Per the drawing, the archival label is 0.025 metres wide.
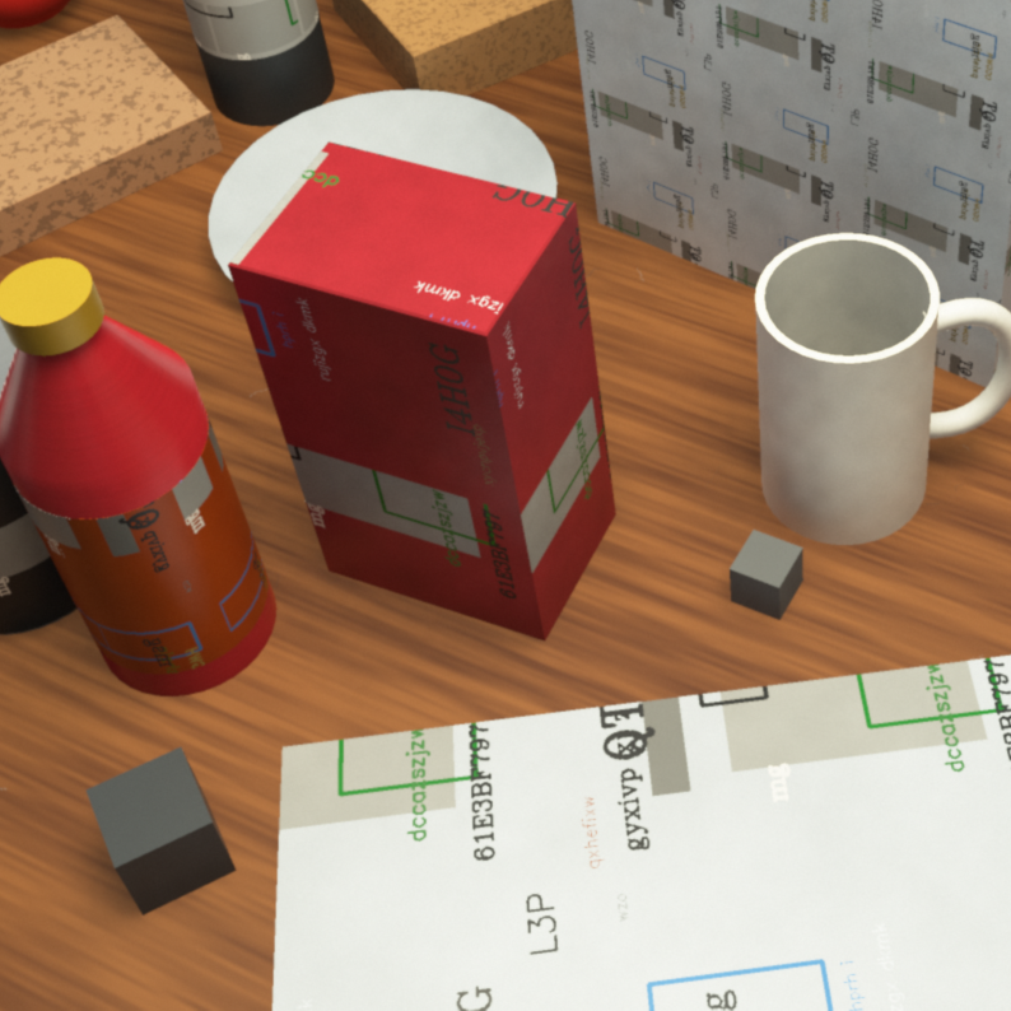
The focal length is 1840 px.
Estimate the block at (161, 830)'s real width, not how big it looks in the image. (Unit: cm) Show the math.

Distance ≈ 60.5 cm
Endpoints: (110, 854), (210, 808)
Apparent span = √((210 - 110)² + (854 - 808)²) = 110 px
True span = distance · apparent span / focal length = 60.5 · 110 / 1840 = 3.6 cm
